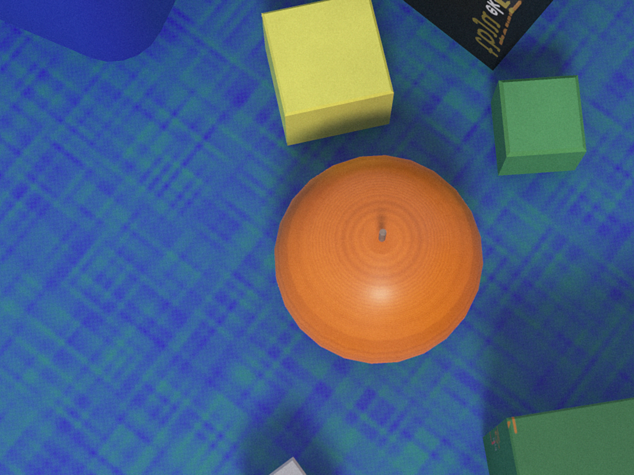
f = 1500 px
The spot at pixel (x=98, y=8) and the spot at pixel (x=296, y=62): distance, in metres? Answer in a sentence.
The spot at pixel (x=98, y=8) and the spot at pixel (x=296, y=62) are 0.078 metres apart.
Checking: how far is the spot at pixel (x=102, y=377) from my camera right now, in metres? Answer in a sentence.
The distance from the camera to the spot at pixel (x=102, y=377) is 0.598 metres.
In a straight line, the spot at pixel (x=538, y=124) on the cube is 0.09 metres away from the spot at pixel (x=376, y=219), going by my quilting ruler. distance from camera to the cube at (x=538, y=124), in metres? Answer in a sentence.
The distance from the camera to the cube at (x=538, y=124) is 0.584 metres.
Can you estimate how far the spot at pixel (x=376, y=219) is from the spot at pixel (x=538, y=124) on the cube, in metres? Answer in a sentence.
The straight-line distance between the spot at pixel (x=538, y=124) on the cube and the spot at pixel (x=376, y=219) is 0.09 metres.
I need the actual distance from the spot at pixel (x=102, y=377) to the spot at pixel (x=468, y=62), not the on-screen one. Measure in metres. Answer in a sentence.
The direct distance between the spot at pixel (x=102, y=377) and the spot at pixel (x=468, y=62) works out to 0.198 metres.
